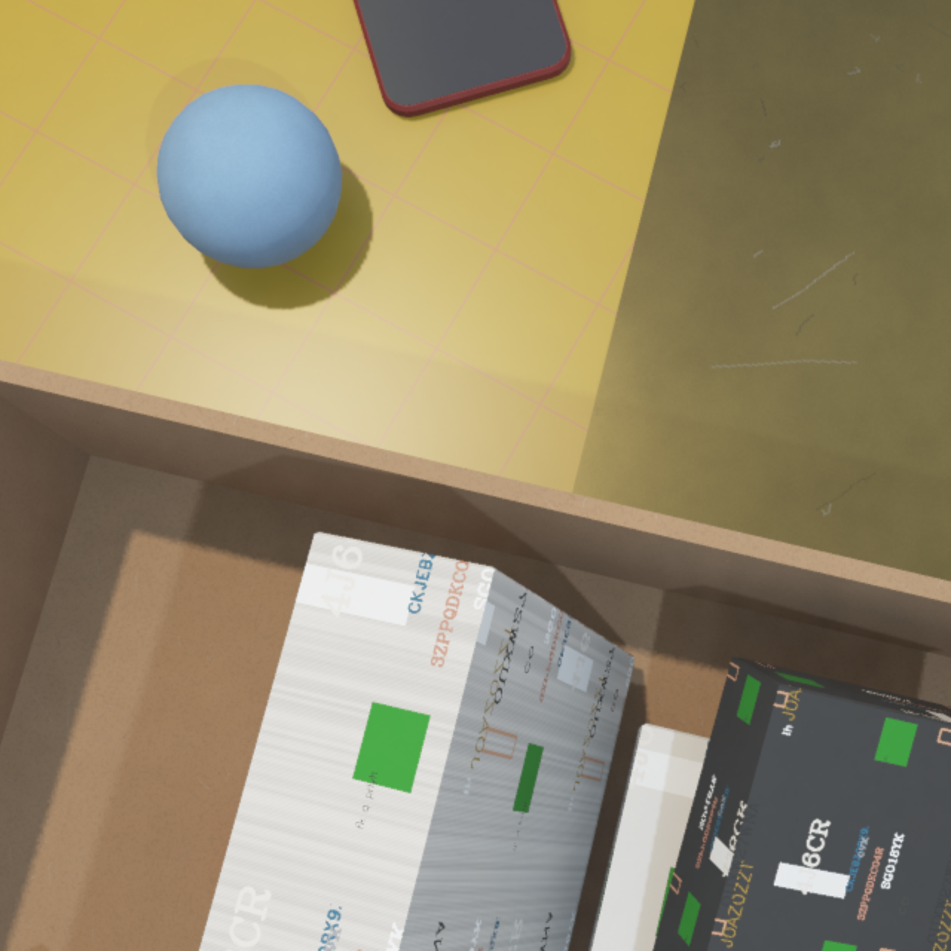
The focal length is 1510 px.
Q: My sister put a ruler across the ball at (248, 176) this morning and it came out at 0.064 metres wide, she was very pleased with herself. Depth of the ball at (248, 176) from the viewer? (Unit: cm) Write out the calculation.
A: Actual size = 6.4 cm (from the question)
Edges: (158, 176), (341, 176)
Apparent size = 341 − 158 = 183 px
Distance = focal length × actual size ÷ apparent size = 1510 × 6.4 ÷ 183 = 52.8 cm
